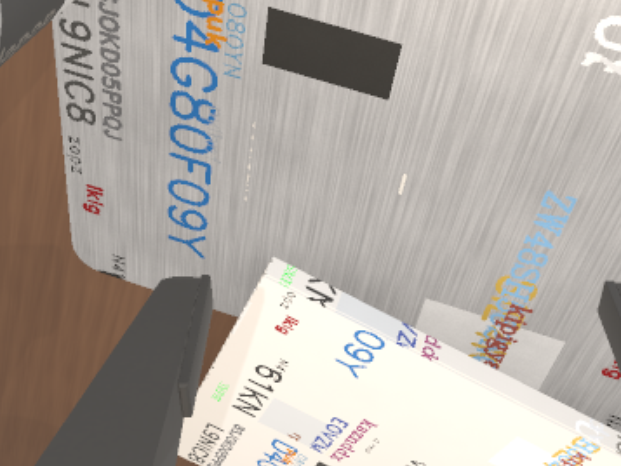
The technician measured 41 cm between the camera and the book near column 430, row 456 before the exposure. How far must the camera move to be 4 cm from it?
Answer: 37 cm
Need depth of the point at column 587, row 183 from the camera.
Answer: 29 cm
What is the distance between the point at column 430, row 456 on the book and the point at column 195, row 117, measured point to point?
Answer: 21 cm
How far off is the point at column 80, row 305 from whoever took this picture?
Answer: 43 cm
